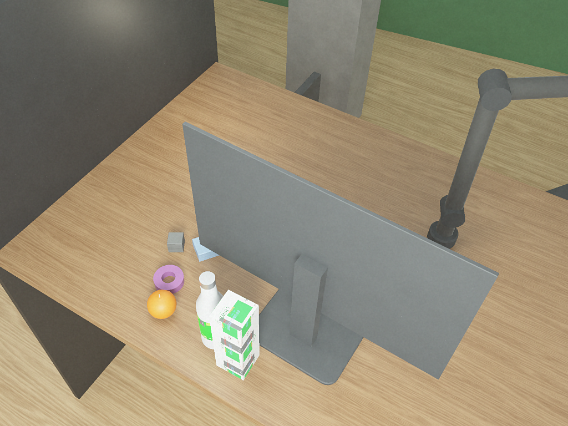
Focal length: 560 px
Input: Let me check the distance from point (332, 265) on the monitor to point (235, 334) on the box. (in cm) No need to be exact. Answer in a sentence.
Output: I get 22 cm.
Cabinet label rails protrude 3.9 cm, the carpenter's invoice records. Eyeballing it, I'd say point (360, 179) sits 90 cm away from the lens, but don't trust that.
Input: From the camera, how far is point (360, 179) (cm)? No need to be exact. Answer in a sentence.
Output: I'd say 154 cm.
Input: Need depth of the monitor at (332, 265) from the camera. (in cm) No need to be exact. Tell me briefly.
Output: 100 cm or so.
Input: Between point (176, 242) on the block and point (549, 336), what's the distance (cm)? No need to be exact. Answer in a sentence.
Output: My estimate is 87 cm.
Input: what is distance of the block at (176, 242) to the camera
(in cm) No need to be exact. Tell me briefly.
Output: Approximately 134 cm.
